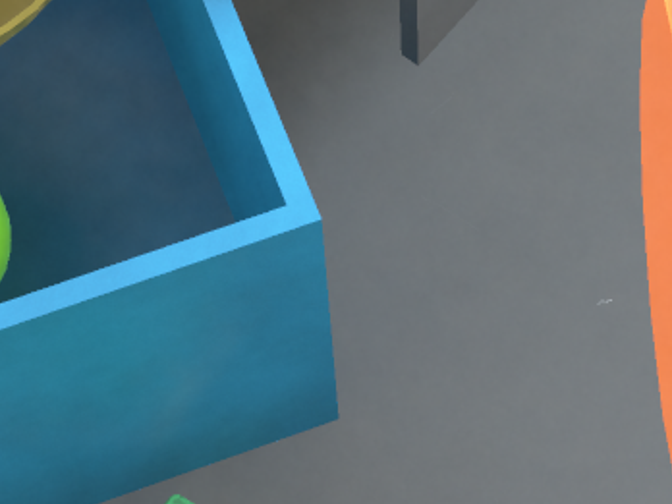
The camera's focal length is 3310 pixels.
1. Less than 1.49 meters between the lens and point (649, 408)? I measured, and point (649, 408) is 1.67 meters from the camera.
no
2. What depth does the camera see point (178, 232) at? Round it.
1.72 meters
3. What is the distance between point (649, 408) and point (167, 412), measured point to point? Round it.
0.25 meters
